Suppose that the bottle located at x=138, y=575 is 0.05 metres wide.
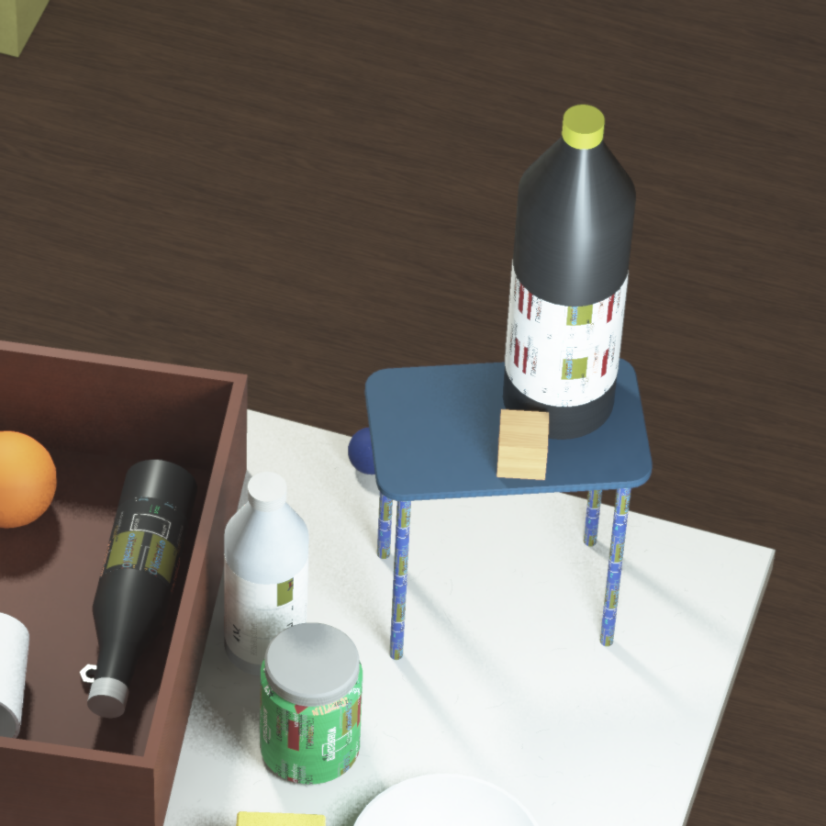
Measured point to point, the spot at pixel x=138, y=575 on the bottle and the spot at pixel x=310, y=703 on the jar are 0.18 metres apart.
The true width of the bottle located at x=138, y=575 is 0.05 metres.
